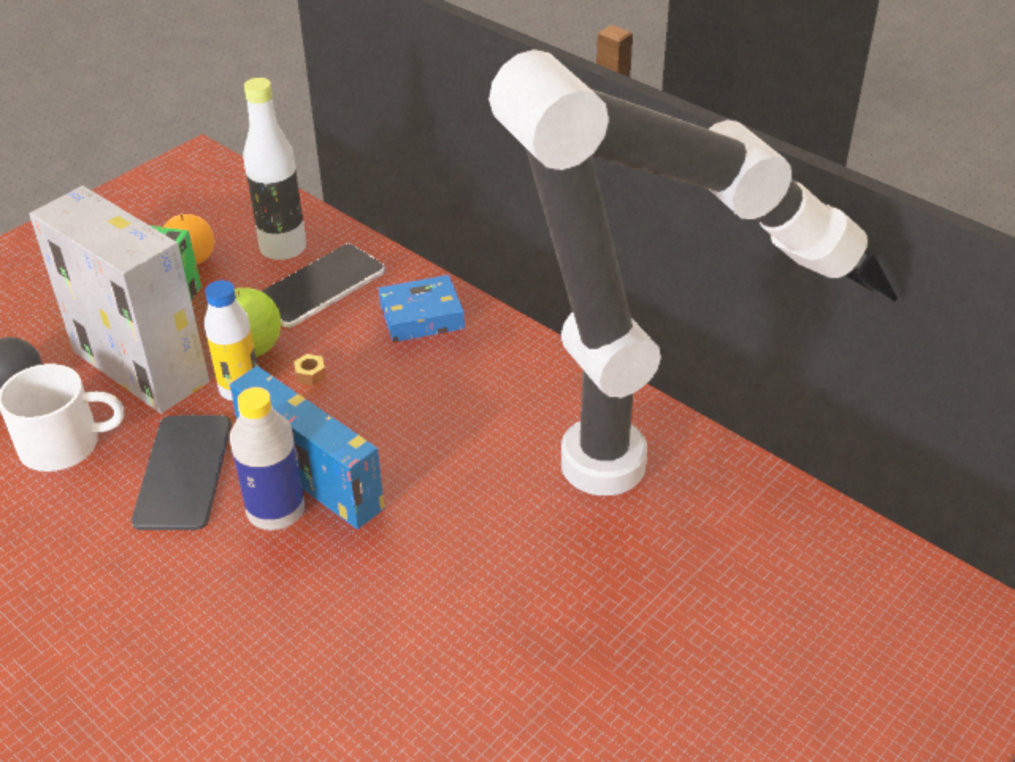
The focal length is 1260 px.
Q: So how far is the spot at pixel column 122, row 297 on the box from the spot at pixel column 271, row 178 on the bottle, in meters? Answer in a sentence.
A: The distance from the spot at pixel column 122, row 297 on the box to the spot at pixel column 271, row 178 on the bottle is 0.3 m.
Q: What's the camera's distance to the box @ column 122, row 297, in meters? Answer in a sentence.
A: The box @ column 122, row 297 is at a depth of 1.3 m.
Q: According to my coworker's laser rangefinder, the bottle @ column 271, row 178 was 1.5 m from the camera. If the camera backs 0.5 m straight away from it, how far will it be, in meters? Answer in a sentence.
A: It works out to 2 m.
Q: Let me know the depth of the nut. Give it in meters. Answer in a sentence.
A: The depth of the nut is 1.4 m.
